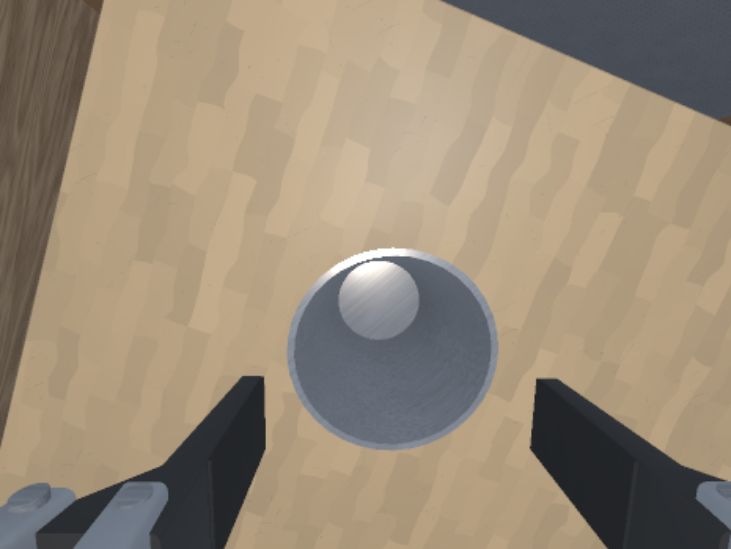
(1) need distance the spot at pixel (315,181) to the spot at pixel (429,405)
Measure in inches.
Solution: 6.1 in
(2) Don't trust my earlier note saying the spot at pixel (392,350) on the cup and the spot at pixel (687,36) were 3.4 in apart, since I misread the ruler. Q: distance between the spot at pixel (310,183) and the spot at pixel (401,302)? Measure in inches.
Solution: 4 in
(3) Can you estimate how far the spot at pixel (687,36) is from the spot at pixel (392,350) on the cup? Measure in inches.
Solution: 29.5 in
